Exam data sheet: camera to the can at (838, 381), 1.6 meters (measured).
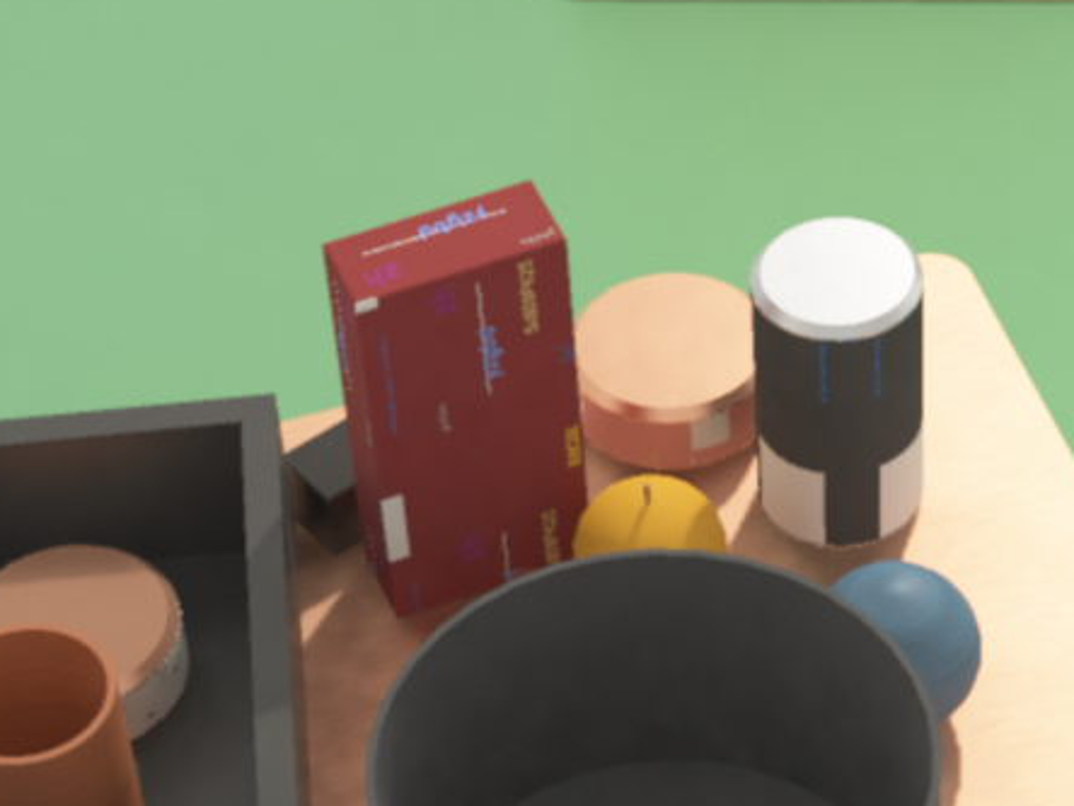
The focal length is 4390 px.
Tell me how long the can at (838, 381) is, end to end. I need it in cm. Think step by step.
Depth ~ 160.0 cm (from the question)
Opposite edges: (836, 219), (836, 545)
Span in pixels = 545 - 219 = 326 px
Real span = depth * span in pixels / focal length = 160.0 * 326 / 4390 = 11.9 cm
